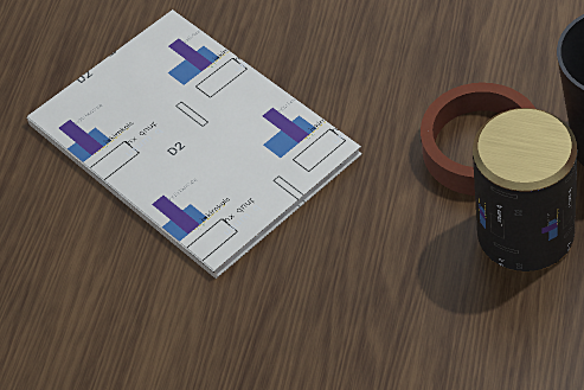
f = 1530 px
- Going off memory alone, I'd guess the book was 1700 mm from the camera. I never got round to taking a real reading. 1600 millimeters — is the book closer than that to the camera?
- Yes.
